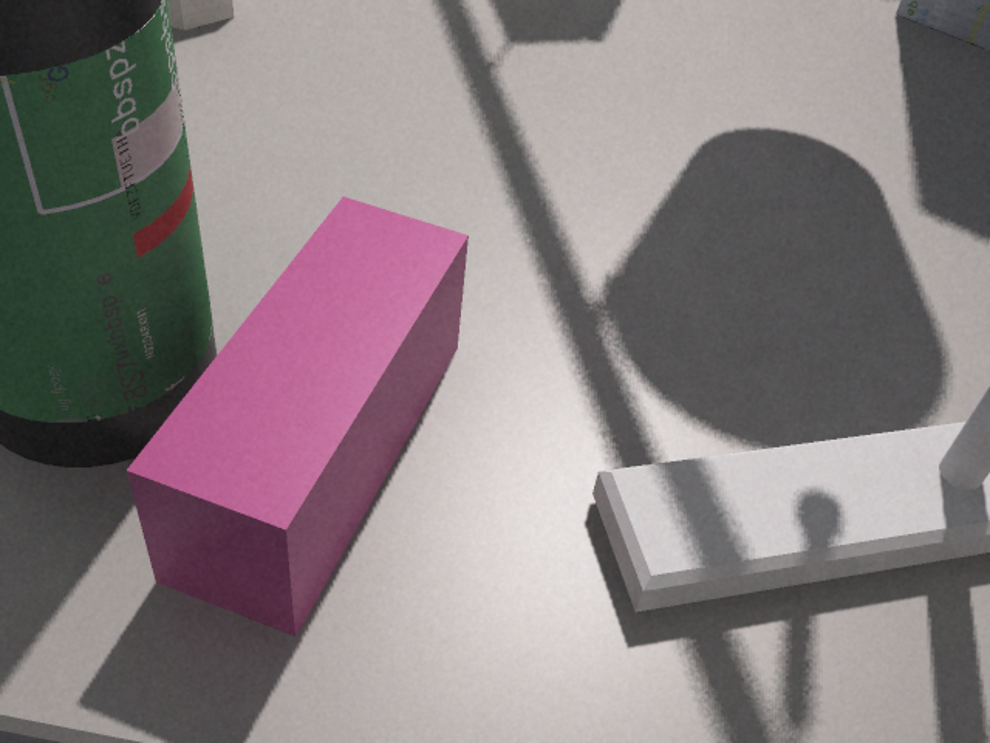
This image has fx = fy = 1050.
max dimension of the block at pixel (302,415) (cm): 9.3
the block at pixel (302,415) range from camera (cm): 19.5
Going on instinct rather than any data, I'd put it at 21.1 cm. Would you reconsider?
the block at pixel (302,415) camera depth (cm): 19.5
